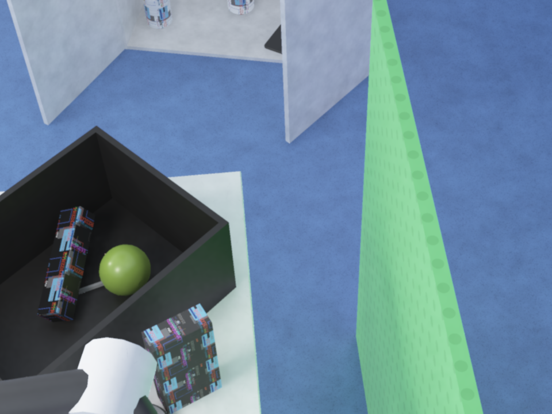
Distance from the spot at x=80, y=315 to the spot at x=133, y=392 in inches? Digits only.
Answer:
24
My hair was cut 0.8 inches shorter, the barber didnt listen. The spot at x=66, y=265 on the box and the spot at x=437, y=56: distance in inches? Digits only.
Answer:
61.5
